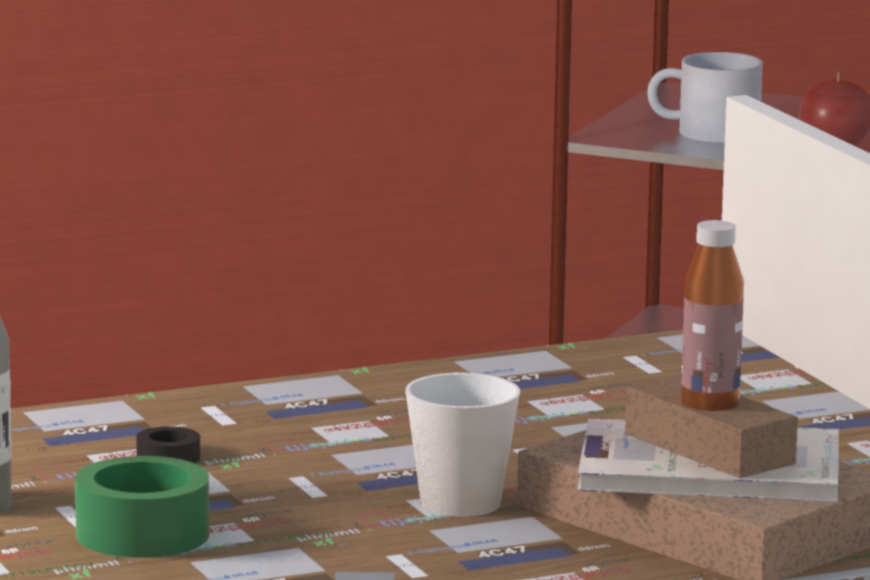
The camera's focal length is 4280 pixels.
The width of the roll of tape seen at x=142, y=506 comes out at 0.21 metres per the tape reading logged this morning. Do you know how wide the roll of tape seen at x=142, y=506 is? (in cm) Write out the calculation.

Physical size = 21.0 cm (your figure)
There's nothing to calculate: the width is 21.0 cm.
